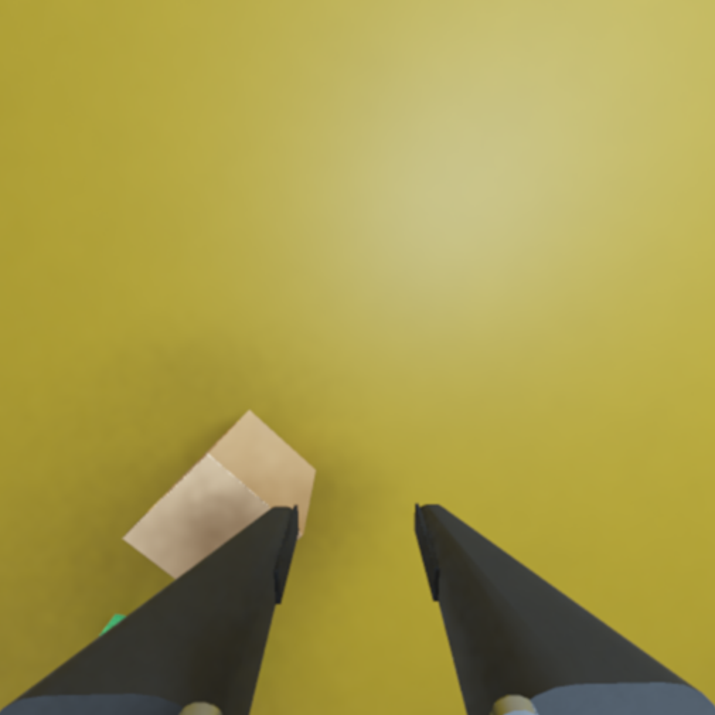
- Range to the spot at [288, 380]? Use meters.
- 0.177 m
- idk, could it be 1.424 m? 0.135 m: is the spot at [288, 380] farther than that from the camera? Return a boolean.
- true
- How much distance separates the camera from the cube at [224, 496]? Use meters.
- 0.129 m
